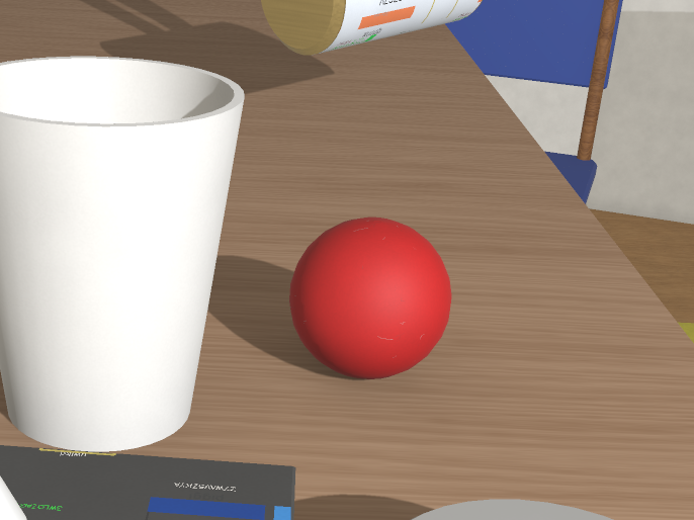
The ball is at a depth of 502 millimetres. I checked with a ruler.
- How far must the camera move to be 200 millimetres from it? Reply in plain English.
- That would be 302 millimetres.
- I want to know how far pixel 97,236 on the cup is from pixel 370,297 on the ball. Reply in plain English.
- Measured in 3D, the distance from pixel 97,236 on the cup to pixel 370,297 on the ball is 130 millimetres.
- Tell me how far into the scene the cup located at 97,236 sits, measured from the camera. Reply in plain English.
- The z-distance from the camera to the cup located at 97,236 is 425 millimetres.
